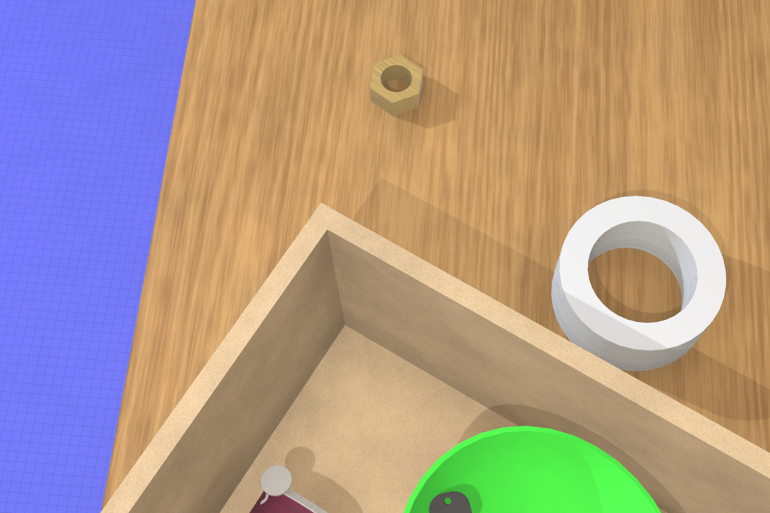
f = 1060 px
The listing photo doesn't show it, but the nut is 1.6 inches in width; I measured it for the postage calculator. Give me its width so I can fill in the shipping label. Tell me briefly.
1.6 inches wide.
